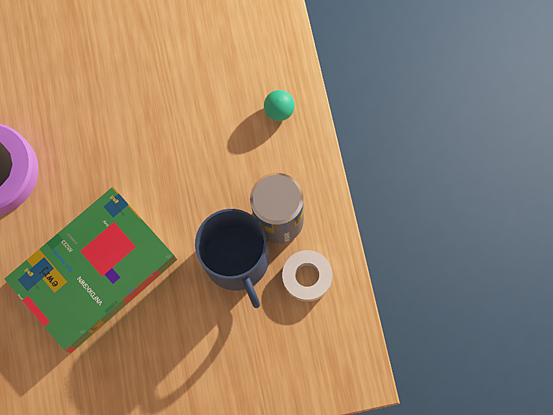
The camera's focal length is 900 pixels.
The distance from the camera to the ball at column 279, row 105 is 48 inches.
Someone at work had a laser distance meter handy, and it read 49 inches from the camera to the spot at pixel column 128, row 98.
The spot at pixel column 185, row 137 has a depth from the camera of 48 inches.
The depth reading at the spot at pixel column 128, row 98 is 49 inches.
